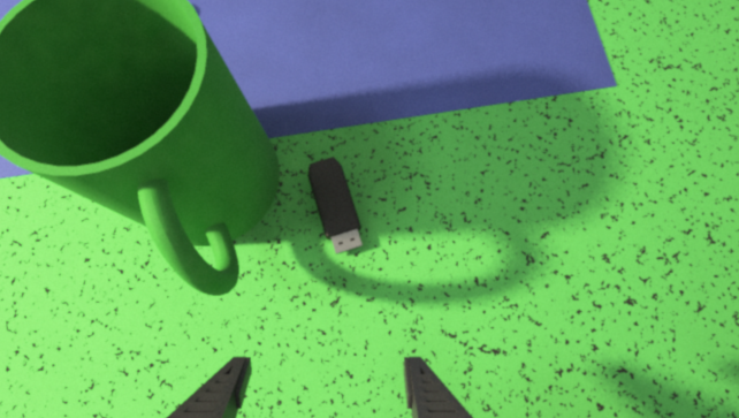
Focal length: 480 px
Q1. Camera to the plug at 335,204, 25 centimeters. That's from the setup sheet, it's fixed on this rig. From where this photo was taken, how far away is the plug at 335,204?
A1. 25 centimeters

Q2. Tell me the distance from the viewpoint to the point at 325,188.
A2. 25.2 centimeters

